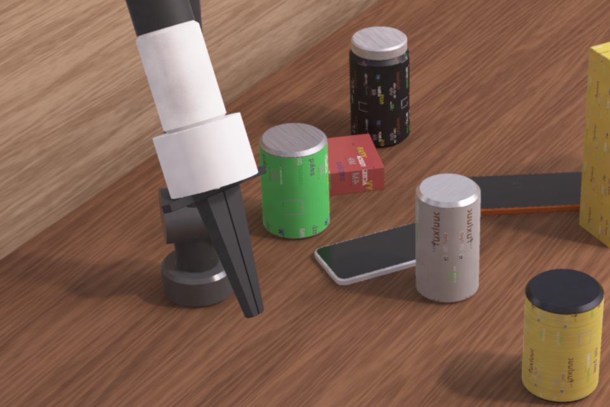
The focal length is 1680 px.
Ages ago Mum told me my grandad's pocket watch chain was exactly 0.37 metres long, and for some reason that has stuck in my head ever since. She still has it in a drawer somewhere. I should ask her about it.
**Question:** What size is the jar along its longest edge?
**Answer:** Maybe 0.14 metres.

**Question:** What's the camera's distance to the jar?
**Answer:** About 1.98 metres from the camera.

